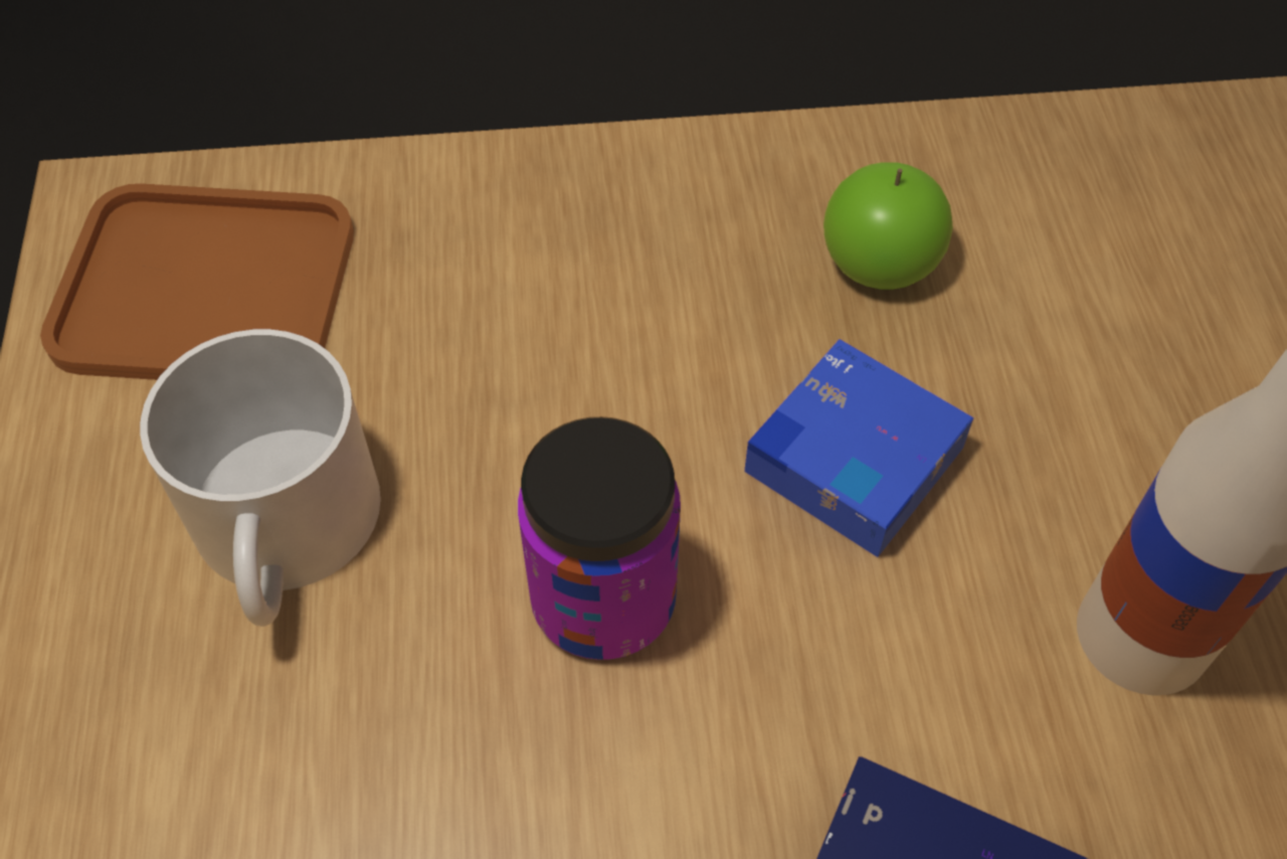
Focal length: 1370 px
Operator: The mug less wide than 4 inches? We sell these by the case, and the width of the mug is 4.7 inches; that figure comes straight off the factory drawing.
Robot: nope
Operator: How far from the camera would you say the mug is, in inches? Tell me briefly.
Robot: Depth: 36.7 inches.
